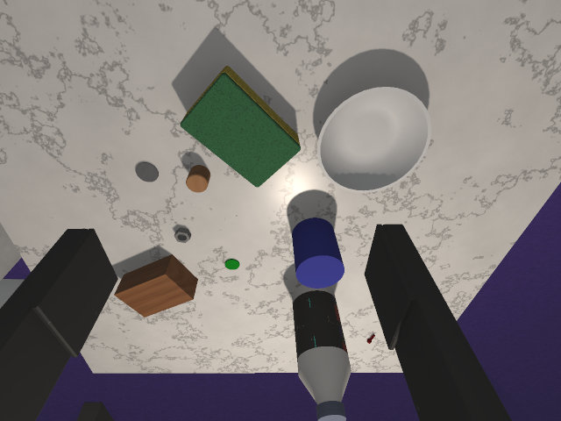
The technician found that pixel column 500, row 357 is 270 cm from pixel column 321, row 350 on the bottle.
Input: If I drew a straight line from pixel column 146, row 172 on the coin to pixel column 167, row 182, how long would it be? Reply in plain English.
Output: 2.8 cm
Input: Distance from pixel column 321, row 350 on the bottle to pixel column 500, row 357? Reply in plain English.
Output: Straight line: 270 cm.
